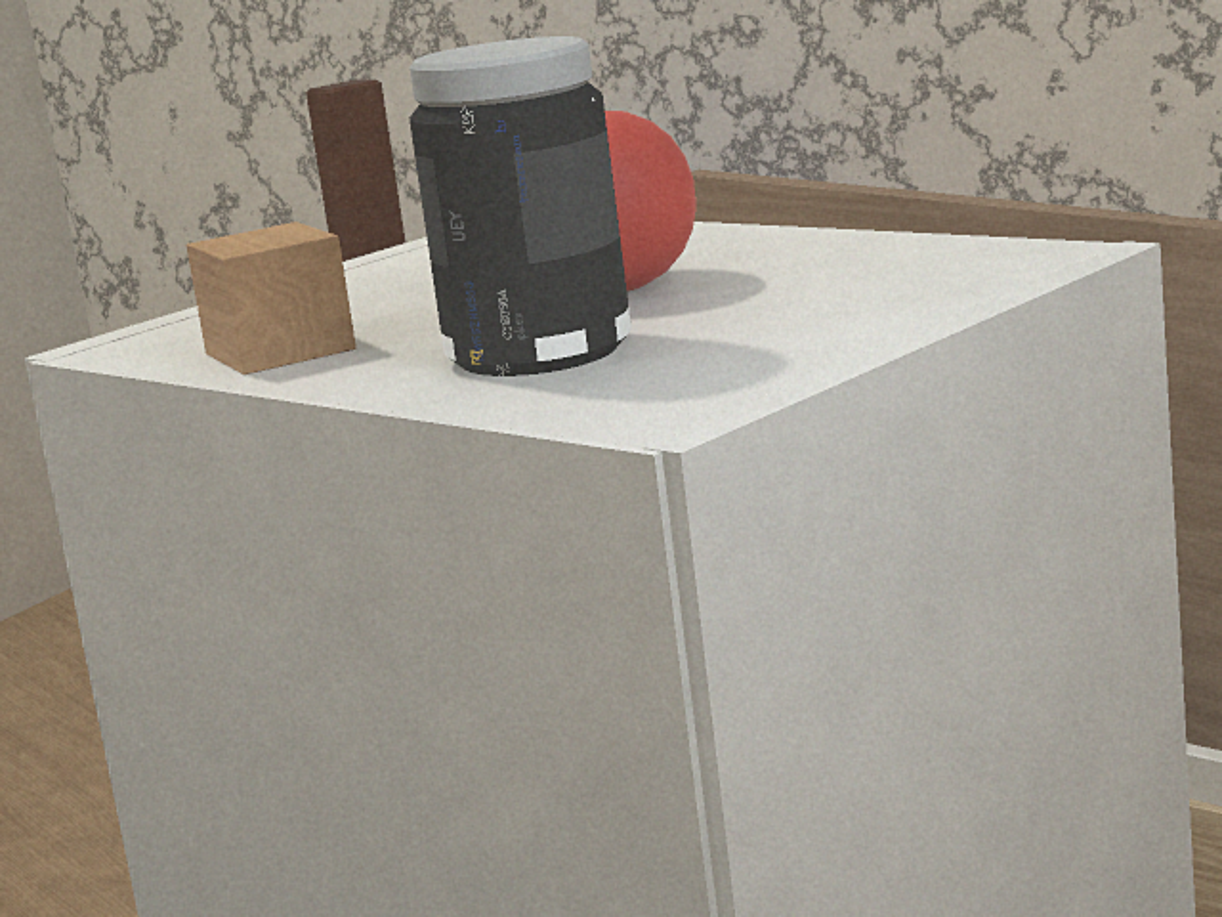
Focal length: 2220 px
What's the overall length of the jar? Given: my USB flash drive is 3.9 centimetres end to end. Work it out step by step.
Distance ≈ 79.2 cm
Opposite edges: (496, 43), (543, 371)
Size in the image = √((543 - 496)² + (371 - 43)²) = 331 px
True size = distance × size in the image / focal length = 79.2 × 331 / 2220 = 11.8 cm
